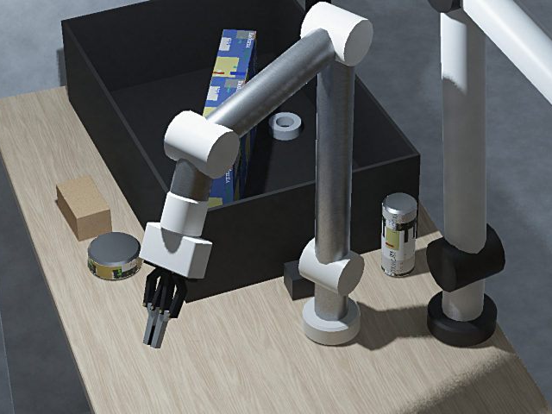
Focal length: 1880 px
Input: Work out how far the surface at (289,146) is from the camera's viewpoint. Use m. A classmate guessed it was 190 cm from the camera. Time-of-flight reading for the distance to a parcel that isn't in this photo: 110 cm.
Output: 3.25 m.
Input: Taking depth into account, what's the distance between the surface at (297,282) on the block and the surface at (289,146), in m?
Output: 0.4 m.
